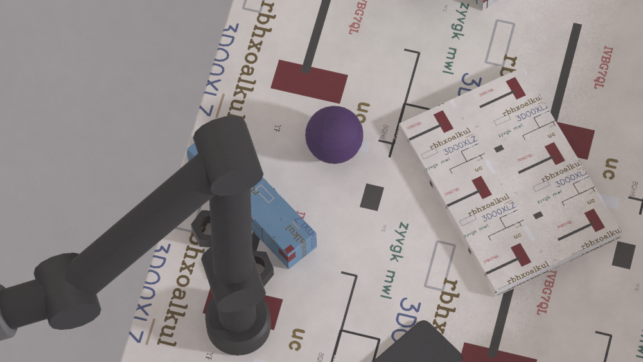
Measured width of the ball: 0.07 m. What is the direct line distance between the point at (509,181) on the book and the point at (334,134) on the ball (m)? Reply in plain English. I get 0.22 m.
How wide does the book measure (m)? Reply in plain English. 0.17 m
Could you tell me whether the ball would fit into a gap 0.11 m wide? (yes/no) Yes.
